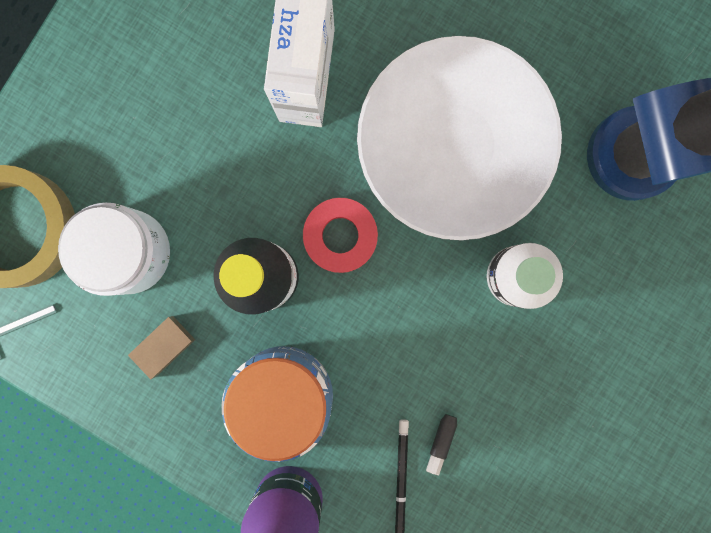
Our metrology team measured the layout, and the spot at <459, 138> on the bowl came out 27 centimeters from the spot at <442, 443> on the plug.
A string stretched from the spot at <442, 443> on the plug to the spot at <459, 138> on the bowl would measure 27 centimeters.
